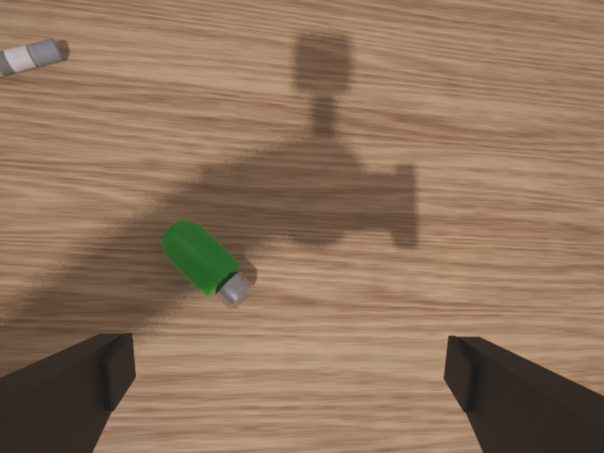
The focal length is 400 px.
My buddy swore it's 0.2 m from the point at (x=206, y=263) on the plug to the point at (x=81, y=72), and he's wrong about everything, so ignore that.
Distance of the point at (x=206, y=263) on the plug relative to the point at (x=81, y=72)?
Taking depth into account, the point at (x=206, y=263) on the plug and the point at (x=81, y=72) are 0.138 m apart.

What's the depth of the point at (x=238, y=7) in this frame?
The point at (x=238, y=7) is at a depth of 0.256 m.

